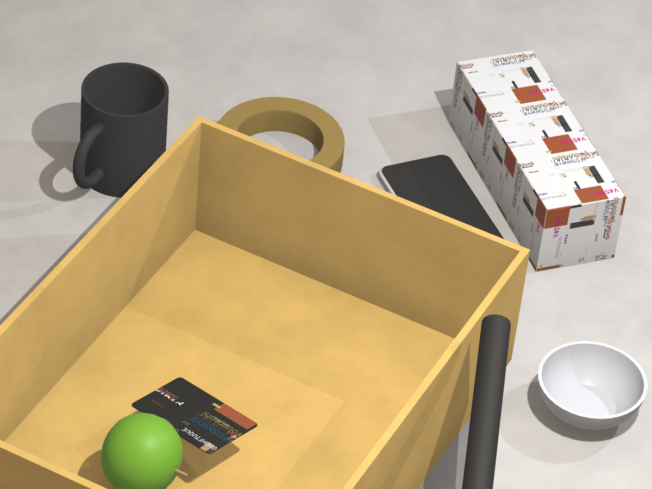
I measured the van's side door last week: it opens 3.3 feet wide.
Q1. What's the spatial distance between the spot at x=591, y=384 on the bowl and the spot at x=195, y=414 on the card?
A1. approx. 1.1 feet

